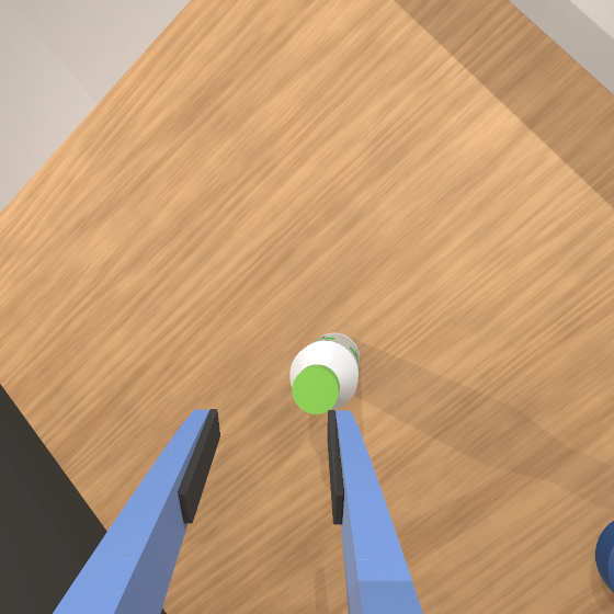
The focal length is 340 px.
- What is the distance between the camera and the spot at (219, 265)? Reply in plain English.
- The spot at (219, 265) has a depth from the camera of 38.7 centimetres.
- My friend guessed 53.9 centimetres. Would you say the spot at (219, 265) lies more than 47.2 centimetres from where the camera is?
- no
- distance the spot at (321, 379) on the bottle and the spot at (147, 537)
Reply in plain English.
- The straight-line distance between the spot at (321, 379) on the bottle and the spot at (147, 537) is 16.1 centimetres.
